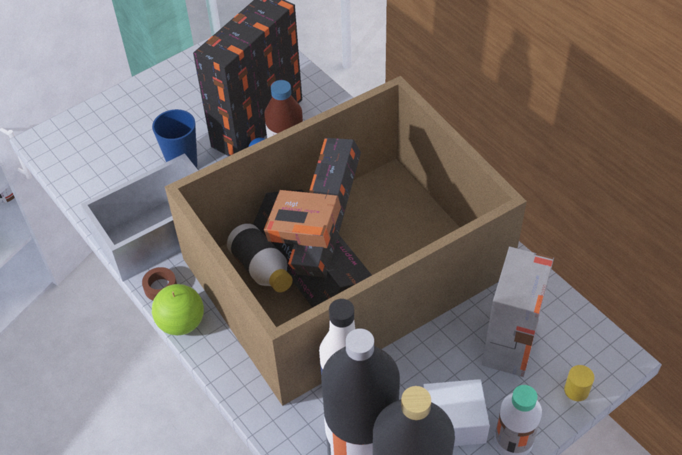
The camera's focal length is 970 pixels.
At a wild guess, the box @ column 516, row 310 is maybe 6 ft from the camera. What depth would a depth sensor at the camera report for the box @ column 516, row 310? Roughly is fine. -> 4 ft.
